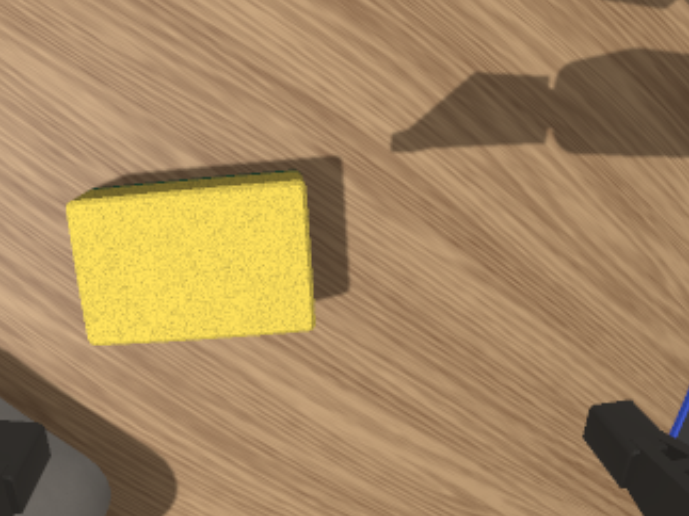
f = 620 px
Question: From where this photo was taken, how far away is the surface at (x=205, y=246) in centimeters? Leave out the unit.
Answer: 27.2

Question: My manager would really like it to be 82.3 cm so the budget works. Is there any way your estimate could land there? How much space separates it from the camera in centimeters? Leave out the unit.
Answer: 27.2

